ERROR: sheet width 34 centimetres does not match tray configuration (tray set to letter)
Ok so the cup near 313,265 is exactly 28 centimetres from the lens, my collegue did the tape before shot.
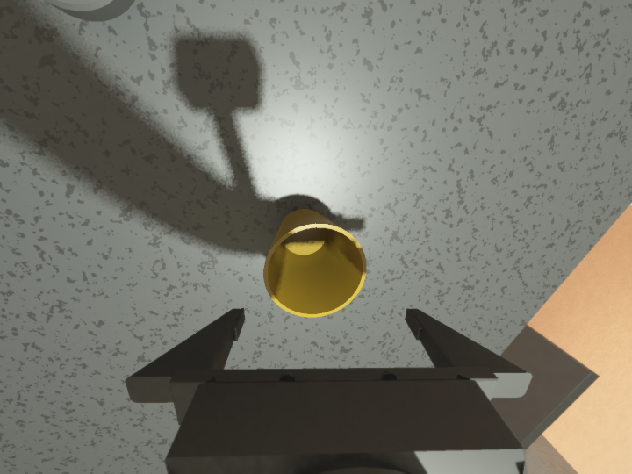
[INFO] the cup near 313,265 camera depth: 28 centimetres
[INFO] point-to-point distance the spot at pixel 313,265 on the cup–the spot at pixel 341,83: 18.7 centimetres
